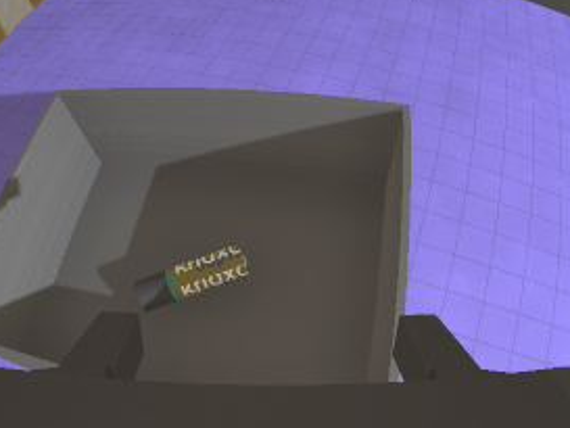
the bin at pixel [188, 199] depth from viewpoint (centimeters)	31.4
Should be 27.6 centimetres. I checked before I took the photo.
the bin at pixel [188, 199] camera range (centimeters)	27.6
